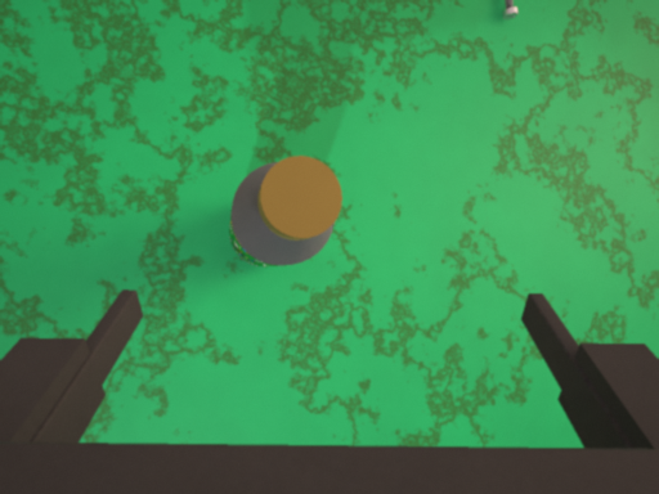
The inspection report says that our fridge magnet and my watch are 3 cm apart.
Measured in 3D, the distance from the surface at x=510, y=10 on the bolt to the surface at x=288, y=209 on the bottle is 31 cm.
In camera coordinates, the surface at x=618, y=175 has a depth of 38 cm.
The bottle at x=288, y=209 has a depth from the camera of 15 cm.
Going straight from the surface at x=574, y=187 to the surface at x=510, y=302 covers 12 cm.
